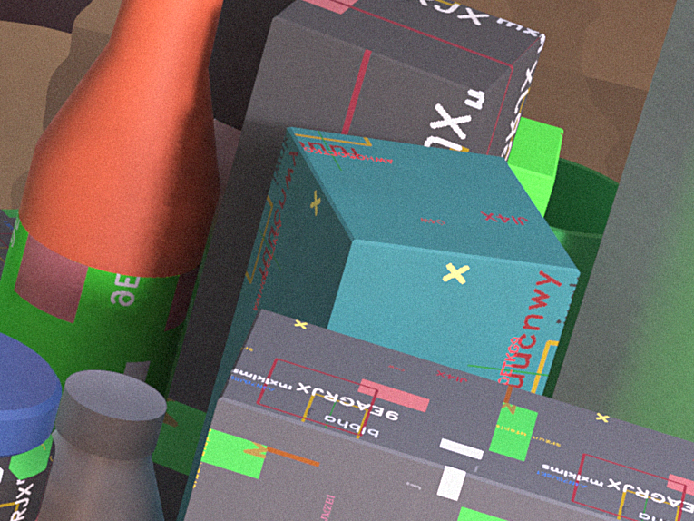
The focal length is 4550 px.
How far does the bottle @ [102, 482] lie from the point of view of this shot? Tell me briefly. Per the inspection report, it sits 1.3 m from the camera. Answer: That's 1.3 m.
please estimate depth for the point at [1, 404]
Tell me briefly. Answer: 1.24 m from the camera.
